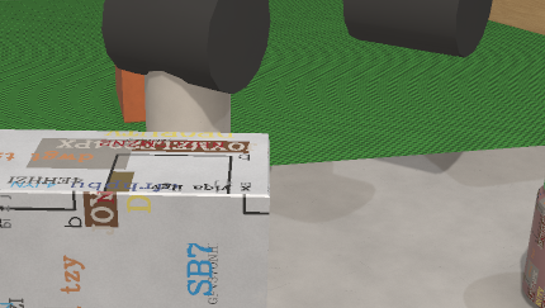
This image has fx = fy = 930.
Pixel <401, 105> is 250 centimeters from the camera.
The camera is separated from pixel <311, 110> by 245.1 centimeters.
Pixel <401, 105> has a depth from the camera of 250 centimeters.
